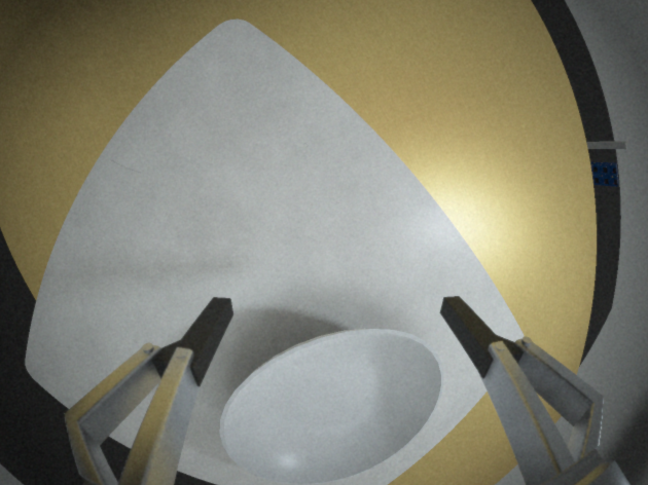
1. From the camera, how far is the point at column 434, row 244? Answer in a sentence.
The camera is 212 mm from the point at column 434, row 244.
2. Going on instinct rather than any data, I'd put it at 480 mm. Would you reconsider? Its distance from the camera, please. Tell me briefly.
Roughly 212 mm from the viewpoint.
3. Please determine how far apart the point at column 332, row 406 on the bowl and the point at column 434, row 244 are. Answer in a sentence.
The distance is about 173 mm.
